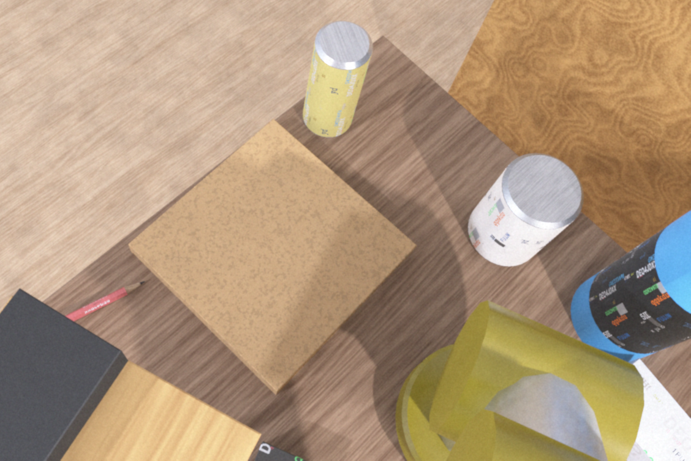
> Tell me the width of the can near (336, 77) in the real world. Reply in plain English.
My estimate is 5cm.
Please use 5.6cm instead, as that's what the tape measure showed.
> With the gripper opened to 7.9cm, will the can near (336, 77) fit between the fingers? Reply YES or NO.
YES
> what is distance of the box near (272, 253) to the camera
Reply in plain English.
It's 76.6cm away.
